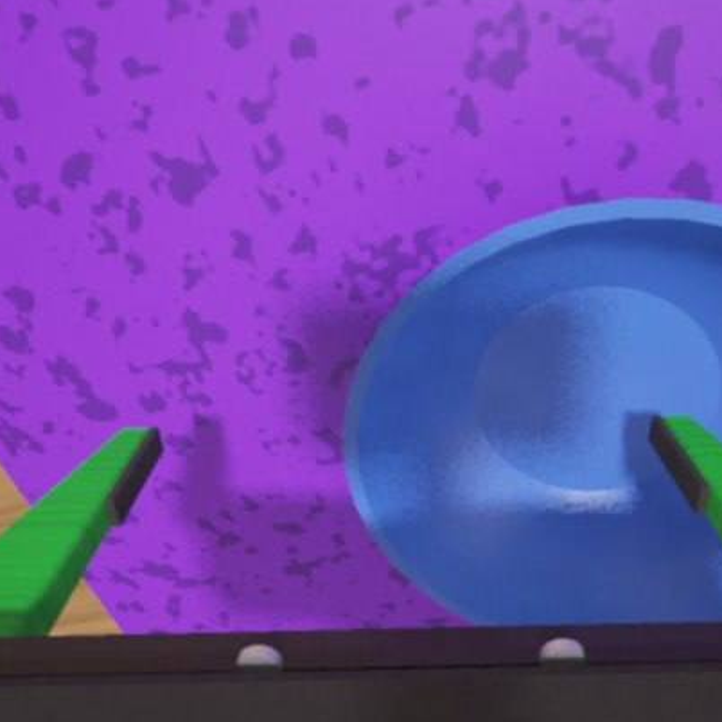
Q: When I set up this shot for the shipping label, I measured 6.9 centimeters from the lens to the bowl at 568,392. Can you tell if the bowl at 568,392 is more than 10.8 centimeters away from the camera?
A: no
